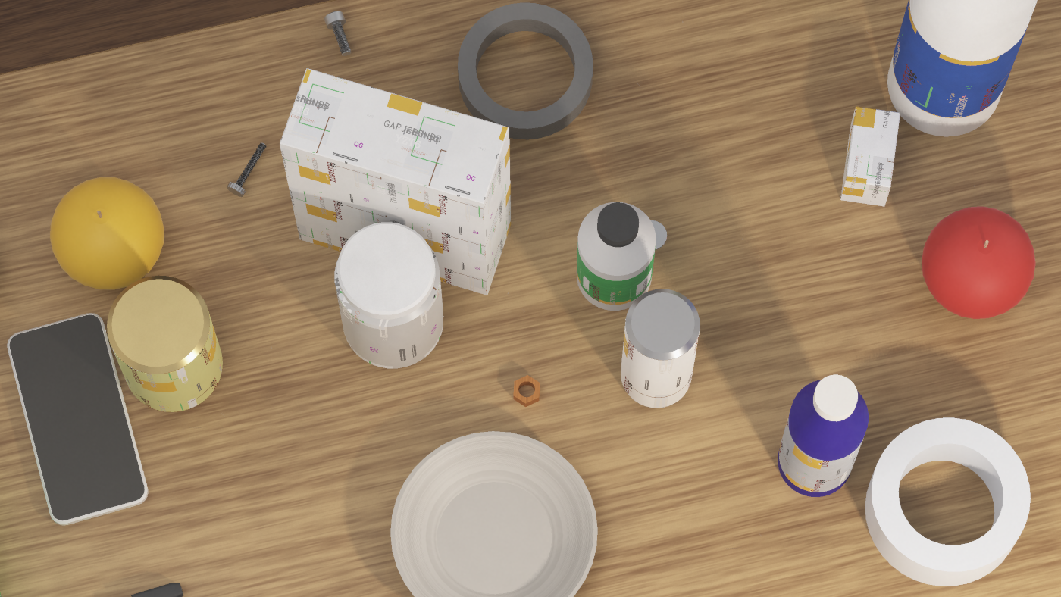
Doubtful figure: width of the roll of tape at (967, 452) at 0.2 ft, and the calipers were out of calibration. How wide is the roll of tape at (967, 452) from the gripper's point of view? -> 0.4 ft
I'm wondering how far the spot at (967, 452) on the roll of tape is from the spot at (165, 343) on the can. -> 1.9 ft
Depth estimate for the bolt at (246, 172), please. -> 8.1 ft
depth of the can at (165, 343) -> 7.7 ft
